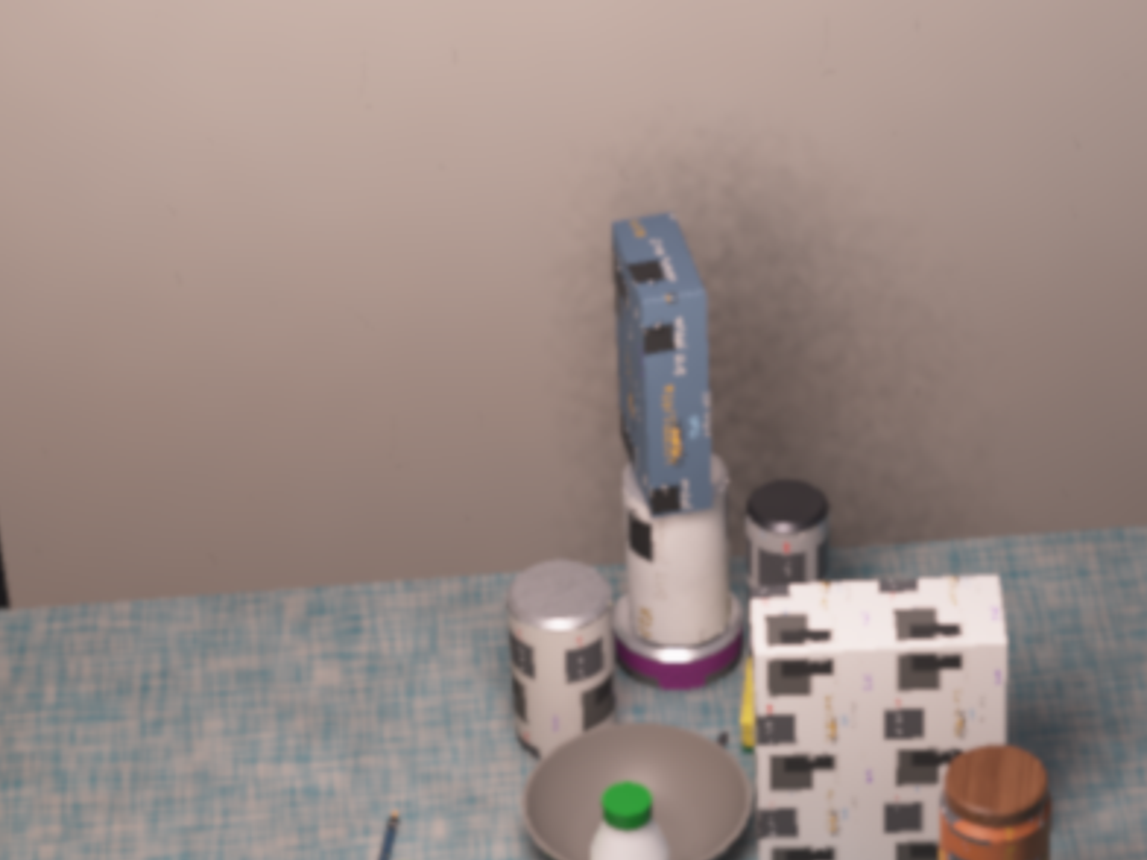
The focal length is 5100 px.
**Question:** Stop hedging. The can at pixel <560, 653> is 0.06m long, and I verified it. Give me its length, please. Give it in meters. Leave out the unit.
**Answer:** 0.06

